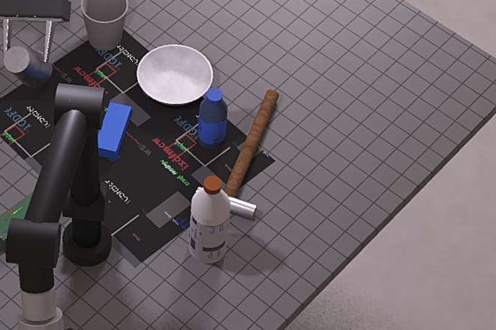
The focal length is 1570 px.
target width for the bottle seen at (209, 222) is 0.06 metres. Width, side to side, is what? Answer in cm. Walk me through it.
Distance ≈ 267.3 cm
Edges: (190, 217), (228, 221)
Span in the image = √((228 - 190)² + (221 - 217)²) = 38 px
Actual span = distance × span in the image / focal length = 267.3 × 38 / 1570 = 6.5 cm
